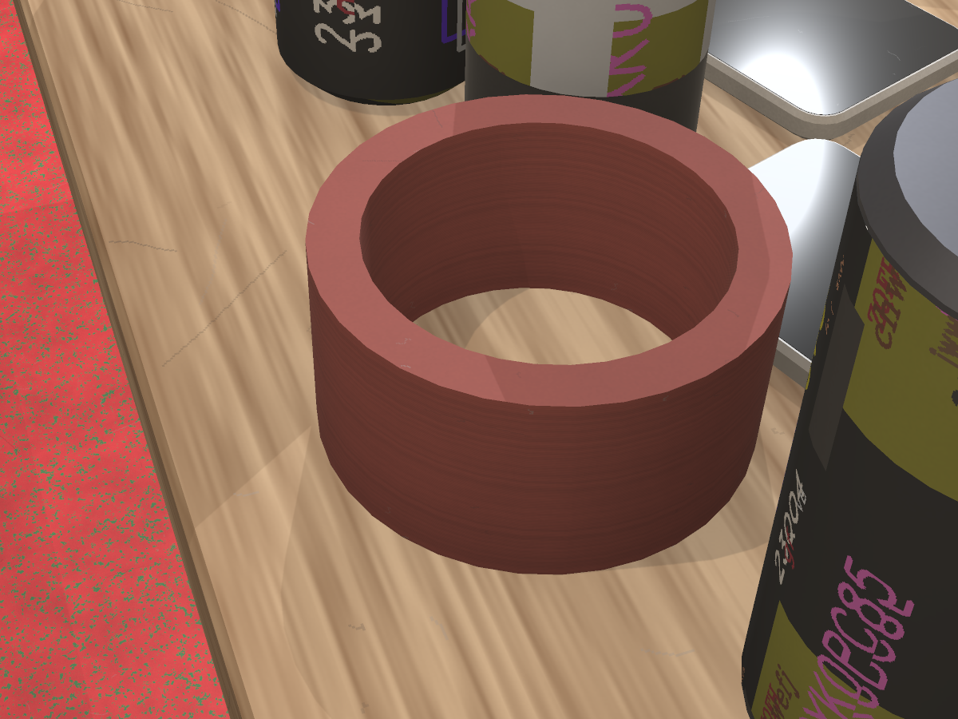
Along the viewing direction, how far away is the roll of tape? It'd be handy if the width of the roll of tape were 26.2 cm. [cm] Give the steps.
True size ~ 9.2 cm
Endpoints: (309, 295), (770, 372)
Size in the image = sqrt((770 - 309)**2 + (372 - 295)**2) = 467 px
Focal length ~ 1570 px
Depth = focal length * true size / size in the image = 1570 * 9.2 / 467 = 30.9 cm
